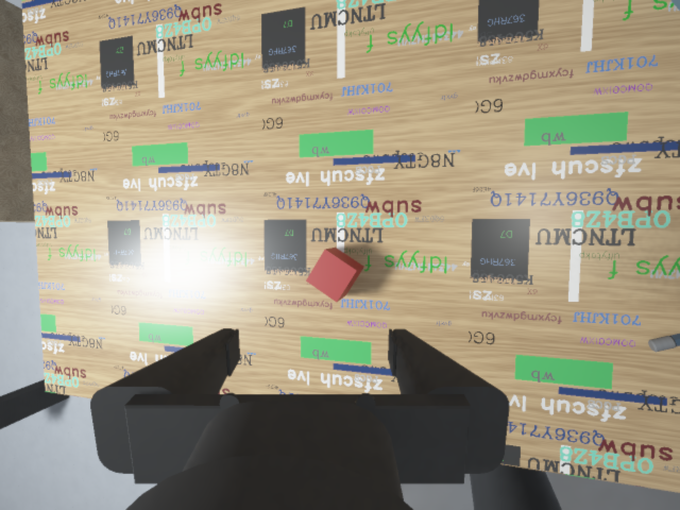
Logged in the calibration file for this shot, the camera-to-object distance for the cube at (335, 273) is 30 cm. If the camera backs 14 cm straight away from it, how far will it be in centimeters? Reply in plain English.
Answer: It works out to 44 cm.
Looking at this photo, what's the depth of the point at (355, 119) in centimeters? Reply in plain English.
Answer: The depth is 32 cm.
